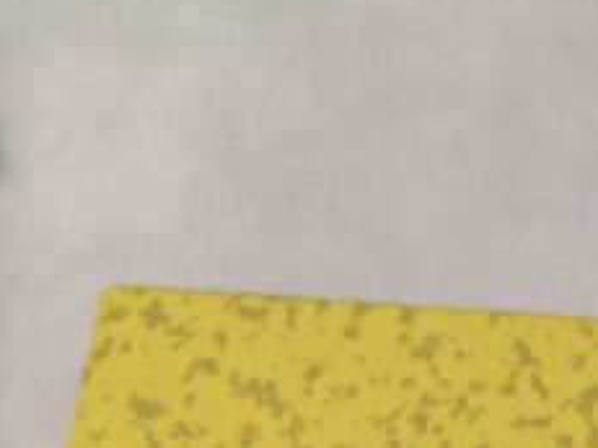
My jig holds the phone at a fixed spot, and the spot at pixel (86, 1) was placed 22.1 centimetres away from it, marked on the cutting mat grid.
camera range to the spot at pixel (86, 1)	22.1 centimetres
